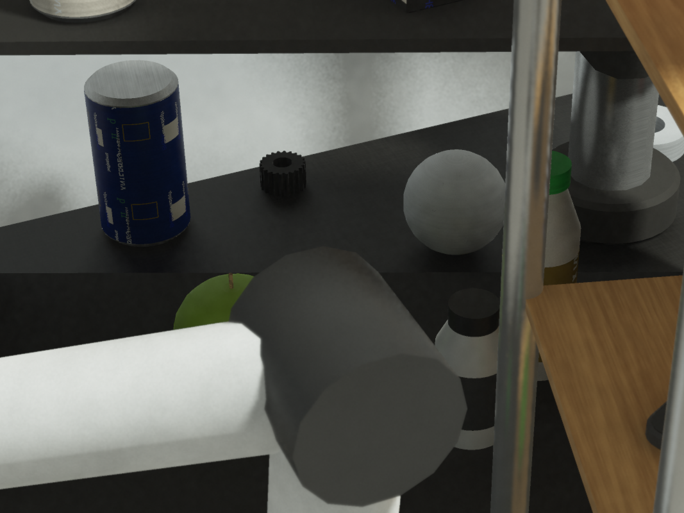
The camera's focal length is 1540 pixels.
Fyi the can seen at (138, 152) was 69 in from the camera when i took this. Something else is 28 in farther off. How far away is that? That would be 97 in.
